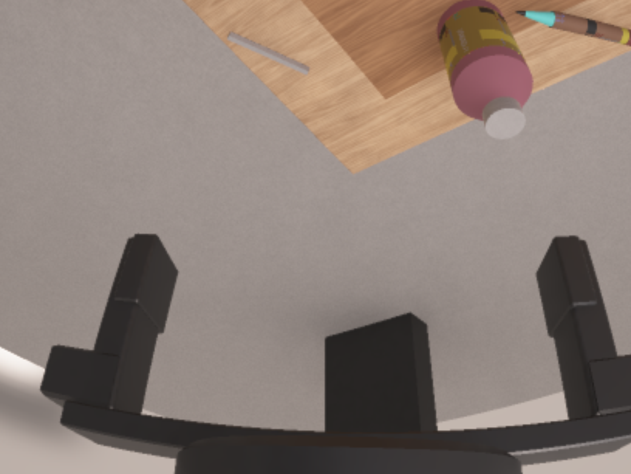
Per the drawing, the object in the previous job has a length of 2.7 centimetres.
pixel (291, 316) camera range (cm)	258.9
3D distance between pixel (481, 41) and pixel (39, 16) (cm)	135.5
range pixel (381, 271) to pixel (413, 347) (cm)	49.6
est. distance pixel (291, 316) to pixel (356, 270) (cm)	59.1
